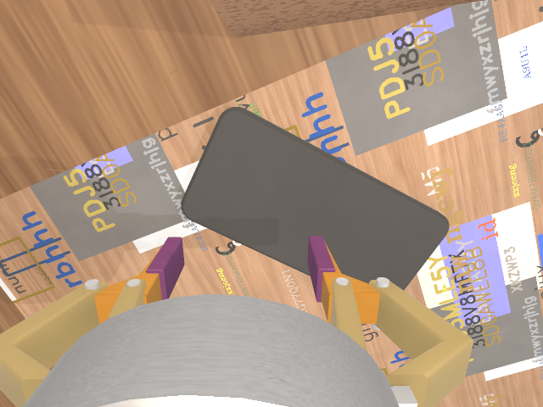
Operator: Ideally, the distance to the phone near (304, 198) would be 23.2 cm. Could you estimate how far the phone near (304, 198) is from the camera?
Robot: 18.4 cm
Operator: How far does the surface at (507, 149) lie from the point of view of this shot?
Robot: 18.2 cm
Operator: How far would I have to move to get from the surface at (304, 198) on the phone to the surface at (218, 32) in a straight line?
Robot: 9.6 cm
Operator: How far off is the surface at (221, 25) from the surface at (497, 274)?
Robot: 21.8 cm
